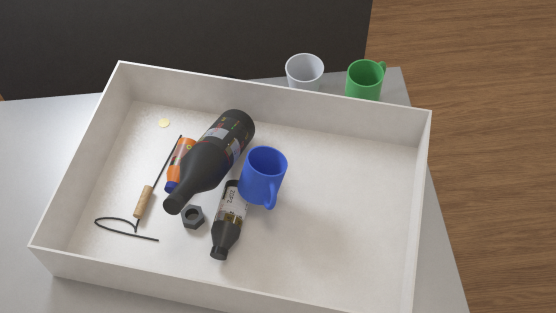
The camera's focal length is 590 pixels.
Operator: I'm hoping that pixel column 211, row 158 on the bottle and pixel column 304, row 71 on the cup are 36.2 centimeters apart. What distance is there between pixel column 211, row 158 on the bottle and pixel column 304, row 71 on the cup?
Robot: Just about 35.4 centimeters.
